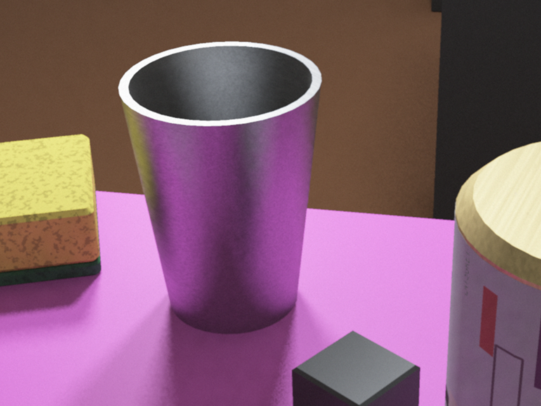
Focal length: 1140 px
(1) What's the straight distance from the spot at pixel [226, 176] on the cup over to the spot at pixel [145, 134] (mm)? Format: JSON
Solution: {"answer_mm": 30}
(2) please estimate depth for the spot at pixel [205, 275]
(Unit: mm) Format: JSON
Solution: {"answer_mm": 398}
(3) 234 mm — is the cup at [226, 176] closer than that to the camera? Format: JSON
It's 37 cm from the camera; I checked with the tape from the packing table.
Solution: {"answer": false}
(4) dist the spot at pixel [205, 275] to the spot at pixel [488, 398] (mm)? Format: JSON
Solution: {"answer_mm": 146}
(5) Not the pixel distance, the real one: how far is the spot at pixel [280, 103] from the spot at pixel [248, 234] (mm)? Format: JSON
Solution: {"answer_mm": 56}
